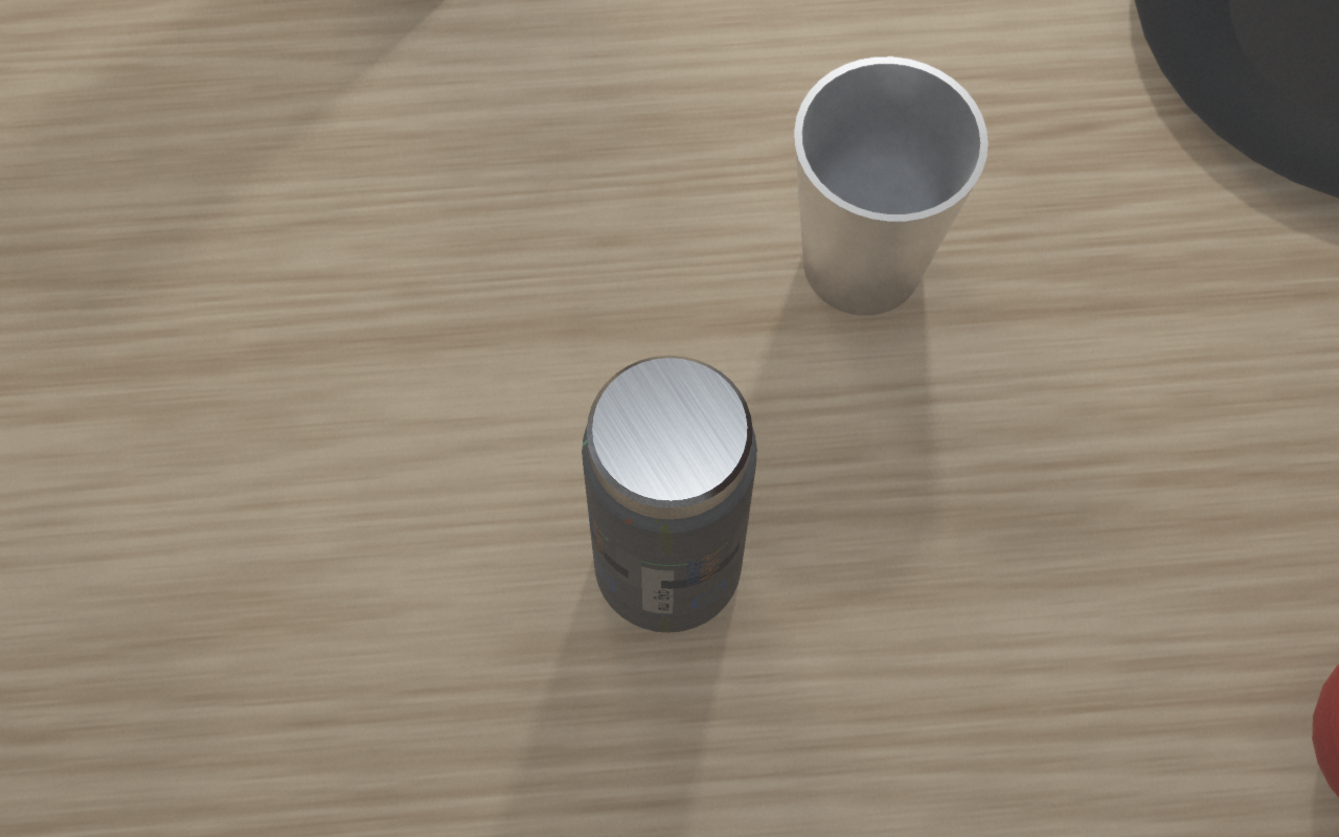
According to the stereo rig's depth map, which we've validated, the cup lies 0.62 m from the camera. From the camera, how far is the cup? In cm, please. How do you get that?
Depth = 62.0 cm (as stated)
Answer: 62.0 cm
